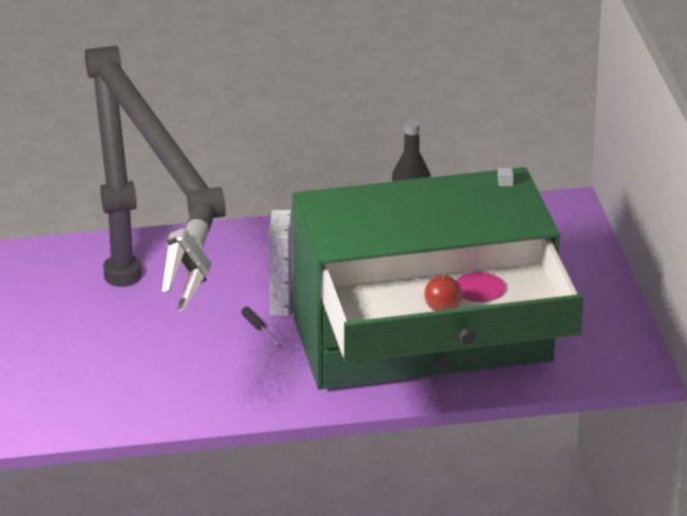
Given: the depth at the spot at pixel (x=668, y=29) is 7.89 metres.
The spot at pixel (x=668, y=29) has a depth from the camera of 7.89 metres.
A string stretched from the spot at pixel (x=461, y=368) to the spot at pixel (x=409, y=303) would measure 0.21 metres.
